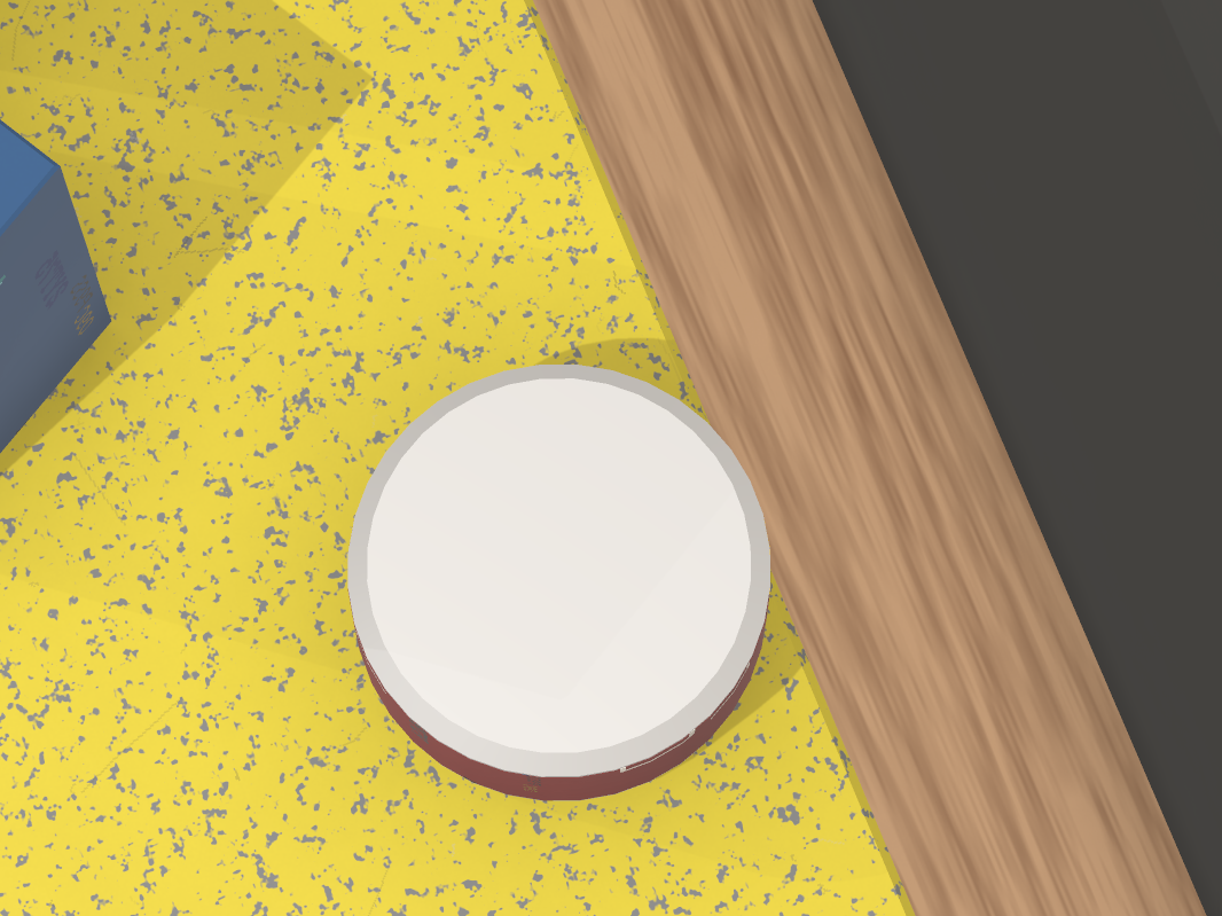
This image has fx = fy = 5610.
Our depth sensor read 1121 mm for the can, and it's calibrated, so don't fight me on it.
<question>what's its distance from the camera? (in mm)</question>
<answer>1121</answer>
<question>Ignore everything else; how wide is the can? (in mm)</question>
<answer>84</answer>
